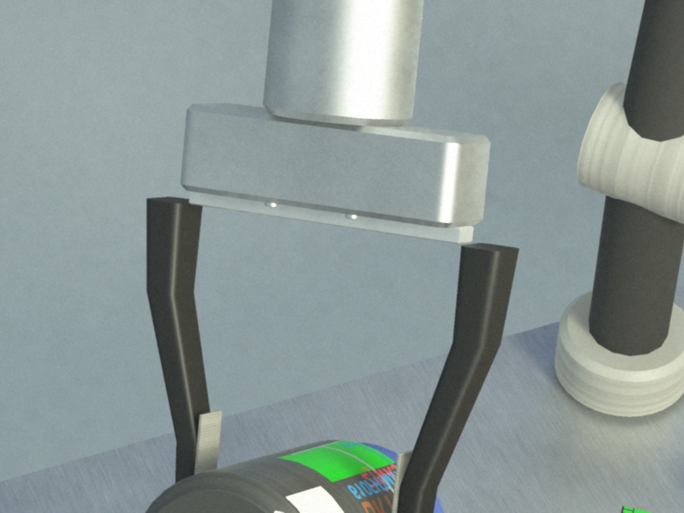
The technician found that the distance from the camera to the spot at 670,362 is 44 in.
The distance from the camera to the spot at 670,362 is 44 in.
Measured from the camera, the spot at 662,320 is 43.7 in away.
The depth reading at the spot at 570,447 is 44 in.
